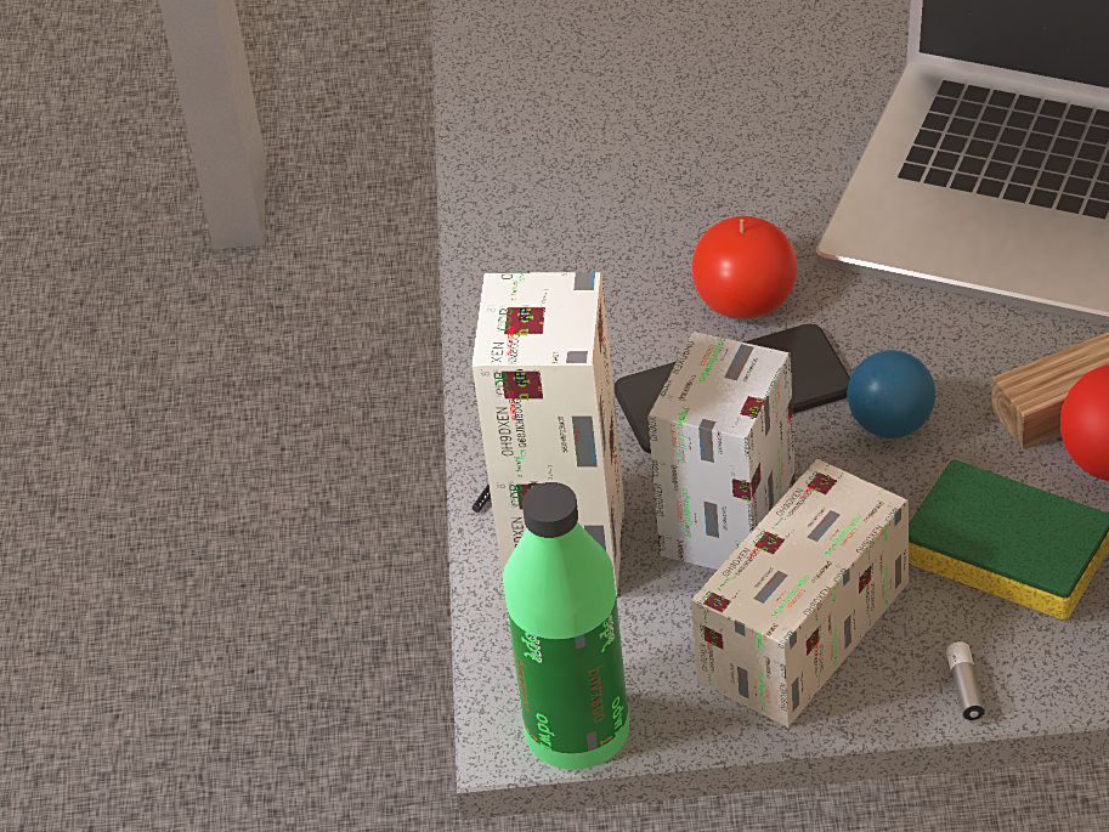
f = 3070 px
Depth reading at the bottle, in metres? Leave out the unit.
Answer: 1.71
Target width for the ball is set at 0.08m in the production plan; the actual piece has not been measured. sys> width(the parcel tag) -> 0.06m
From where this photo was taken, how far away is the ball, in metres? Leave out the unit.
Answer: 1.94
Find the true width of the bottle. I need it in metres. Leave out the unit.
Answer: 0.06
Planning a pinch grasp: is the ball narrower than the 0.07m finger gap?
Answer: yes
